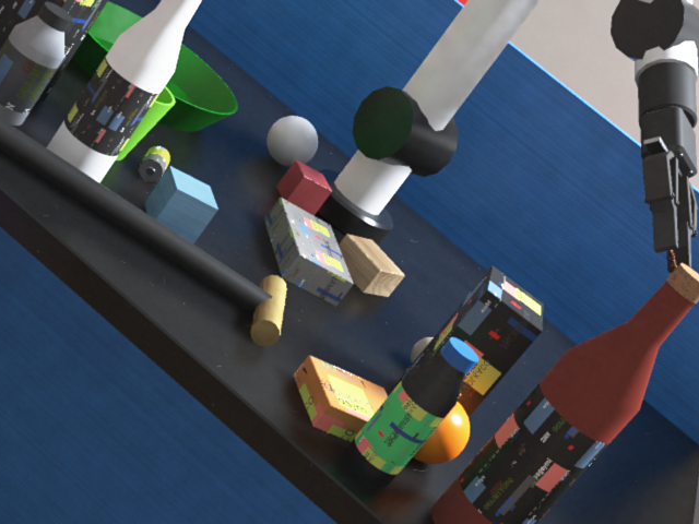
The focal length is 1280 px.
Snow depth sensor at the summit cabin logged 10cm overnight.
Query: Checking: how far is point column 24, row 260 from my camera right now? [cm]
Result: 211.5cm.
